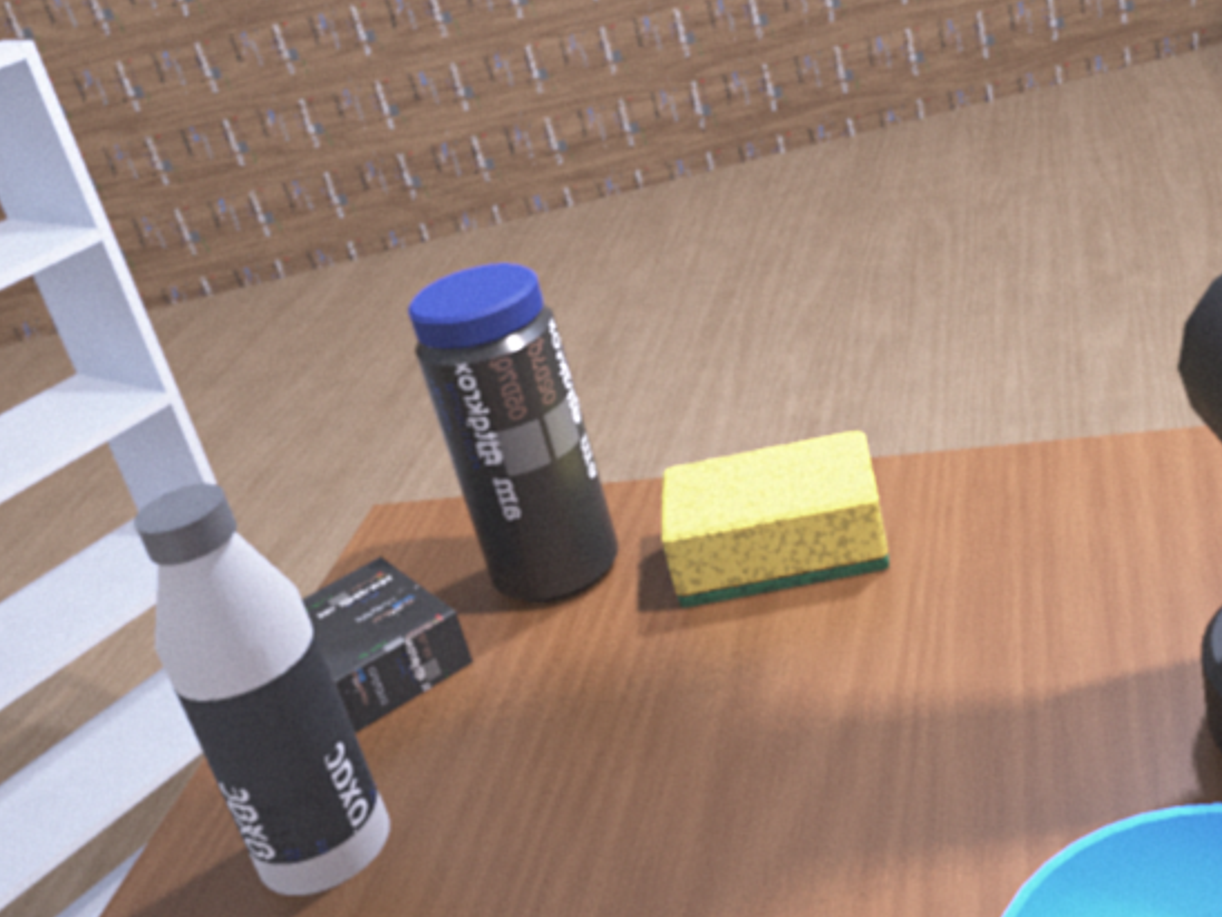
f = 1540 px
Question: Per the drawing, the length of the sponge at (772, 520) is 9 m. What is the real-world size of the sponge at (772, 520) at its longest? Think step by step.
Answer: 9 m can't be right, so I'll go by the picture.
Distance from the camera ≈ 65.3 cm
Opposite edges: (663, 541), (877, 499)
Size in the image = √((877 − 663)² + (541 − 499)²) = 218 px
Actual size = distance from the camera × size in the image ÷ focal length = 65.3 × 218 ÷ 1540 = 9.2 cm
